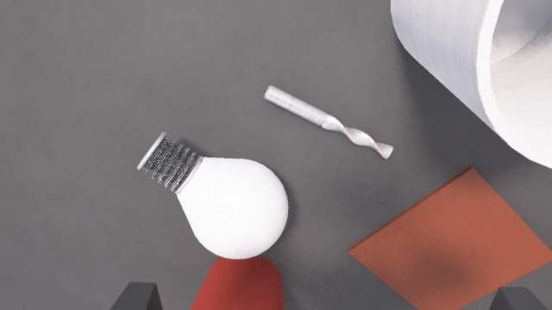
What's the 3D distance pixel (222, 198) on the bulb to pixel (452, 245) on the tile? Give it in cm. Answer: 16.4
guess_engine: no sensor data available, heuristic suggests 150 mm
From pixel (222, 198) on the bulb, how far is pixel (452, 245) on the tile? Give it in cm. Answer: 16.4
